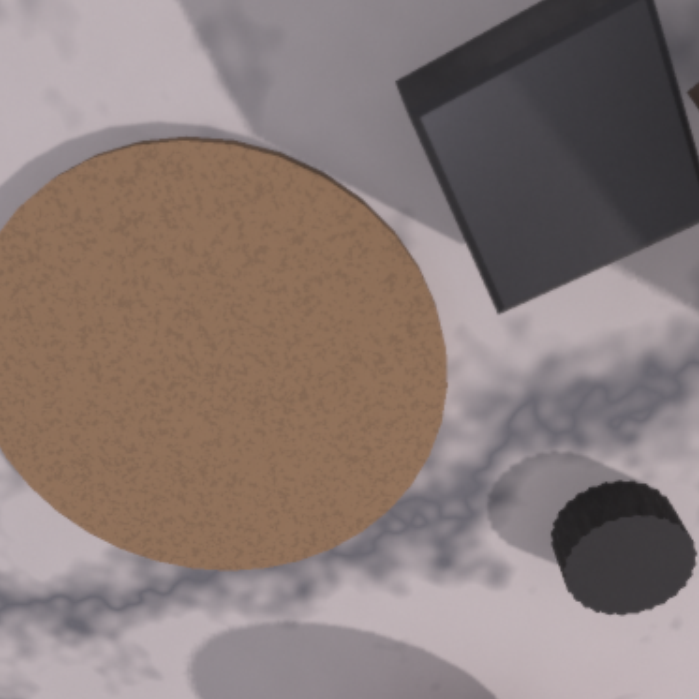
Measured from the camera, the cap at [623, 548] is 6.9 in away.
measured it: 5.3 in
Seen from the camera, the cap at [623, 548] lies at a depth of 5.3 in.
